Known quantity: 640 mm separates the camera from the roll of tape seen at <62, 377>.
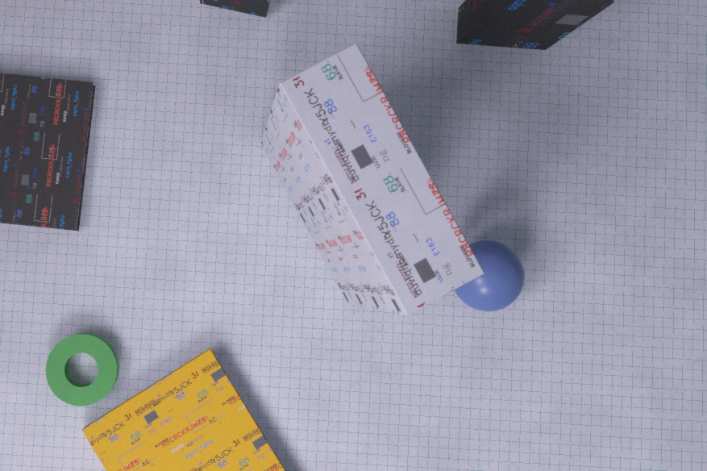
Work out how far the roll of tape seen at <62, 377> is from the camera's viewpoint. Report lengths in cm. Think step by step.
Distance = 64.0 cm (your figure)
Answer: 64.0 cm
